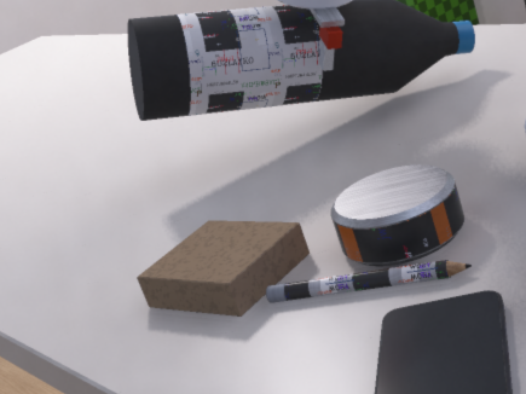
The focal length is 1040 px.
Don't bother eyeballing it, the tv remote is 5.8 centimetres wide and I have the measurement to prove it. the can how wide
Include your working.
Distance from the camera ~ 66.9 cm
Opposite edges: (338, 234), (459, 196)
Size in pixels = sqrt((459 - 338)**2 + (234 - 196)**2) = 127 px
True size = distance from the camera * size in pixels / focal length = 66.9 * 127 / 1040 = 8.2 cm
